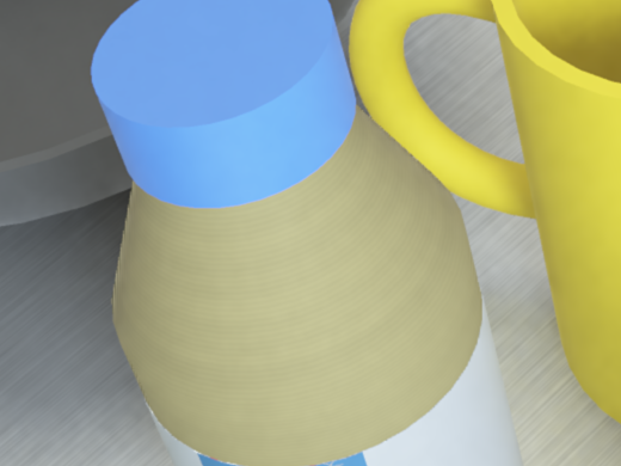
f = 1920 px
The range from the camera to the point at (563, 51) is 333 mm.
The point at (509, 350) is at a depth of 355 mm.
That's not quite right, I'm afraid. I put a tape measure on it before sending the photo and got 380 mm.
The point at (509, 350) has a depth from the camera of 380 mm.
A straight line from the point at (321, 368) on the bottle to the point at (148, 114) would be 42 mm long.
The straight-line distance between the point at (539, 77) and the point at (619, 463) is 84 mm.
